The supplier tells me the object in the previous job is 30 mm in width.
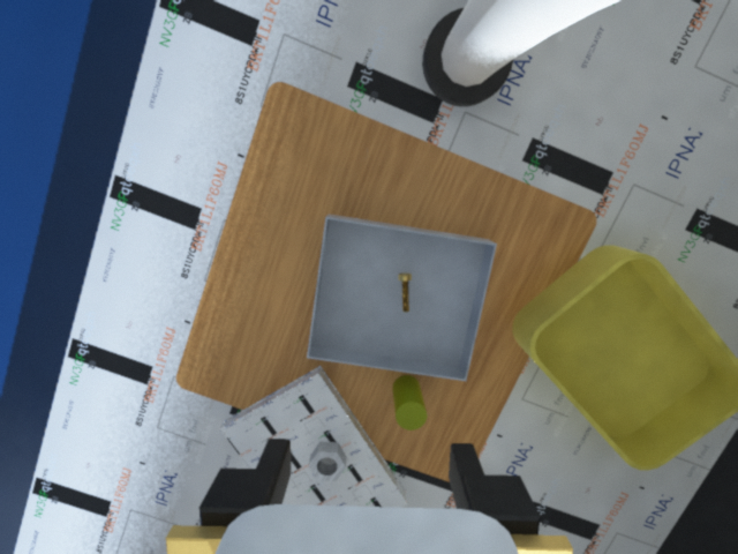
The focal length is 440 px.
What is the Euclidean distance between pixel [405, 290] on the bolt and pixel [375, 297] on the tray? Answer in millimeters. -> 37 mm
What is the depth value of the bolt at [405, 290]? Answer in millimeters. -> 496 mm
